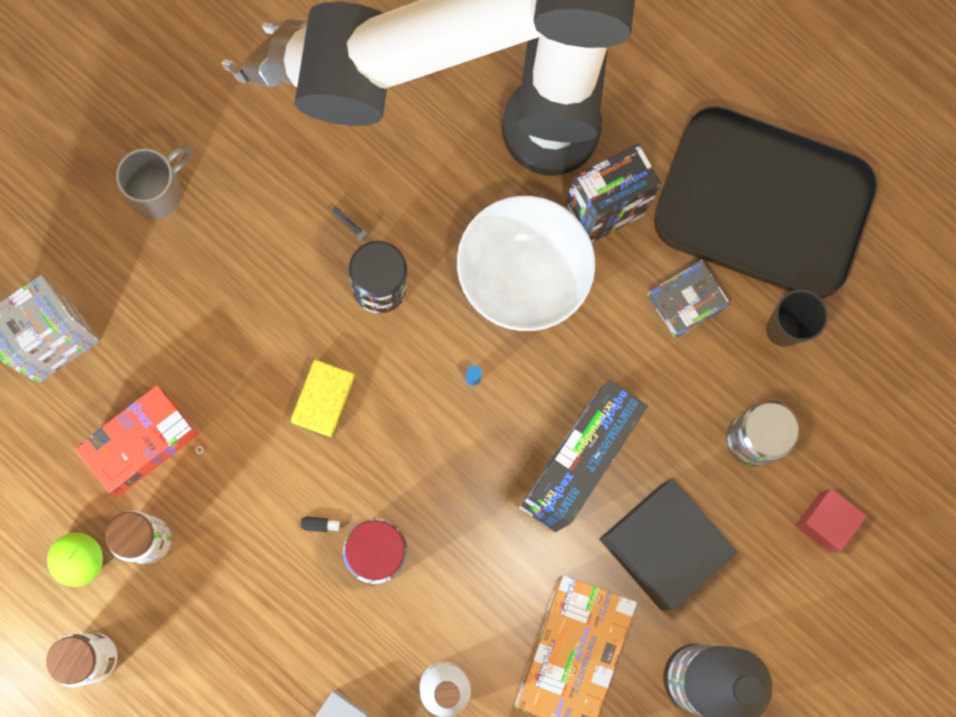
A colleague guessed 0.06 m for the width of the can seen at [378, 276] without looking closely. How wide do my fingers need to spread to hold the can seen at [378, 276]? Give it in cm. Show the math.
Depth ≈ 191.1 cm
Edges: (350, 276), (407, 276)
Size in pixels = 407 − 350 = 57 px
Focal length ≈ 1520 px
Real size = depth × size in pixels ÷ focal length = 191.1 × 57 ÷ 1520 = 7.2 cm
